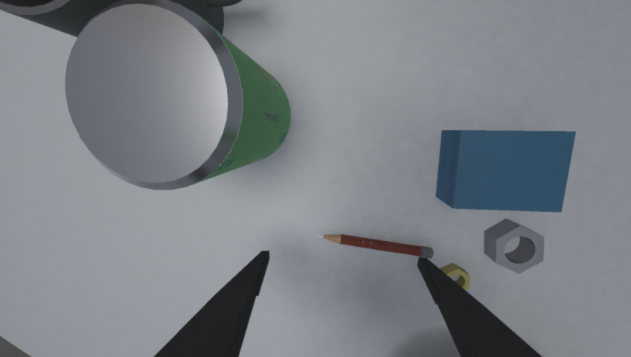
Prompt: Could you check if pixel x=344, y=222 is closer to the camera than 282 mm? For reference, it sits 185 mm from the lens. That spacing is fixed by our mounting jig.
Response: yep

